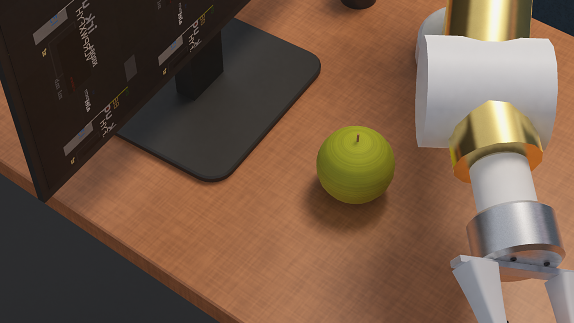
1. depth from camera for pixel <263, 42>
114.5cm
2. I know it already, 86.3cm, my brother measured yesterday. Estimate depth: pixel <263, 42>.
86.3cm
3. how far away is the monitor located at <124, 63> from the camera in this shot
68.6cm
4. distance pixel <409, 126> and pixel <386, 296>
16.7cm
